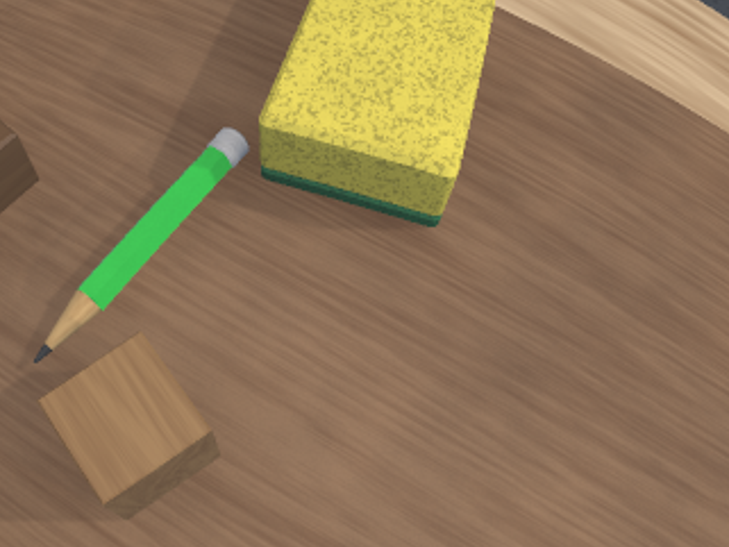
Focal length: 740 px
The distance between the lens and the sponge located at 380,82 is 21.4 centimetres.
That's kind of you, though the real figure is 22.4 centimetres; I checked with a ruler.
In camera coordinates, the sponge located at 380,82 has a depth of 22.4 centimetres.
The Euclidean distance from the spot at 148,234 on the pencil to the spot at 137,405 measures 6.3 centimetres.
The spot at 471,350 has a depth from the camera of 22.4 centimetres.
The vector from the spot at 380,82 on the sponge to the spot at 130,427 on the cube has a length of 12.6 centimetres.
